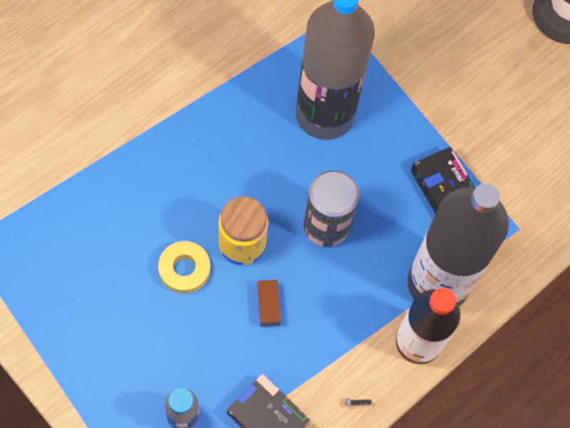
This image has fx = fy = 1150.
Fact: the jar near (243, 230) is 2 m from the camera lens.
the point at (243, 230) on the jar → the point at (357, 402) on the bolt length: 0.4 m
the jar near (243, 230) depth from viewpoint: 2 m
